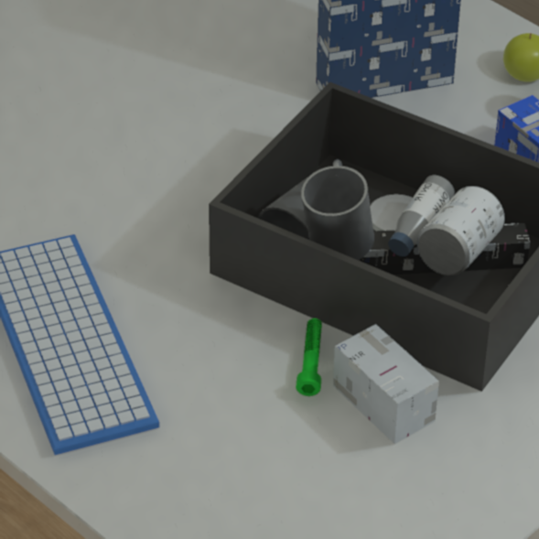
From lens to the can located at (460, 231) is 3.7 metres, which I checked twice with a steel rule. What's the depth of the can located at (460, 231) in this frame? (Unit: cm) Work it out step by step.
Depth = 370.0 cm (given)
No estimate is needed, so the answer is 370.0 cm.
